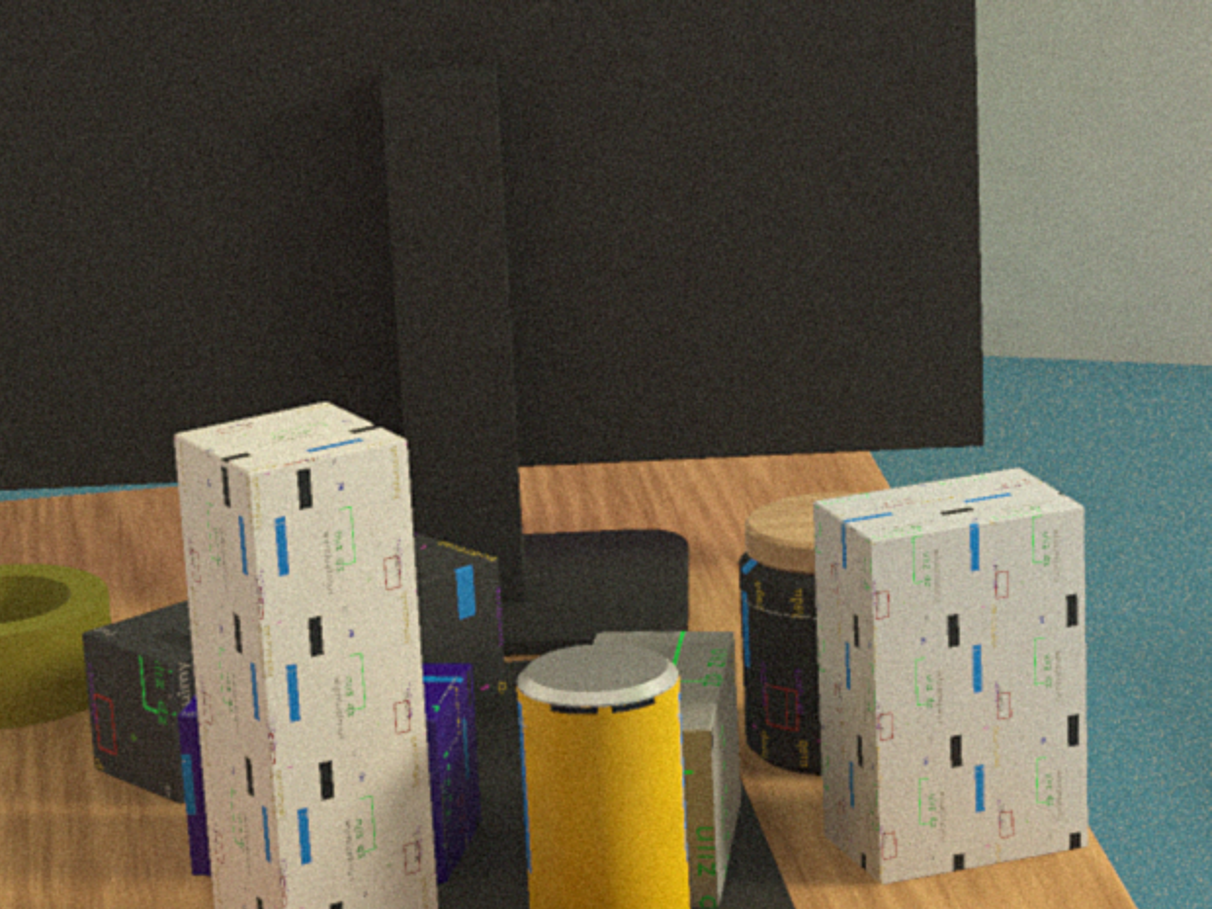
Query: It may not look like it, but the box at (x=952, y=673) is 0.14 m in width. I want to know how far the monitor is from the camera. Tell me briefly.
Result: The camera is 2.75 m from the monitor.
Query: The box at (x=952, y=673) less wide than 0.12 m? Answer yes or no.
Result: no
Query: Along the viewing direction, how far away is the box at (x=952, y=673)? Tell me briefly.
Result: It's 2.35 m away.
